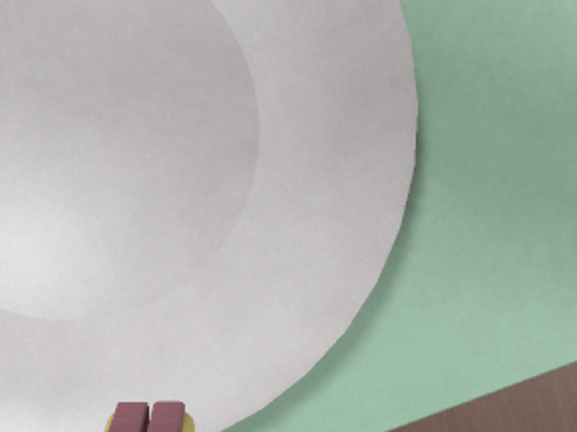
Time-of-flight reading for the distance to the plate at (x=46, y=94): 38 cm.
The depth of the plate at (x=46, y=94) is 38 cm.
